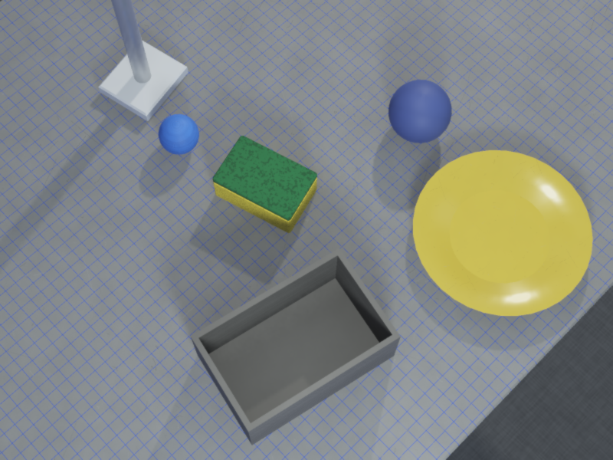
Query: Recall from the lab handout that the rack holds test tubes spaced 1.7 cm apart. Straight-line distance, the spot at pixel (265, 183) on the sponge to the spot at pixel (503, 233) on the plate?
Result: 25.1 cm
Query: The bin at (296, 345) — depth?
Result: 94.5 cm
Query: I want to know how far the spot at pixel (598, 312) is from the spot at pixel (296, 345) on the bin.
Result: 101.2 cm
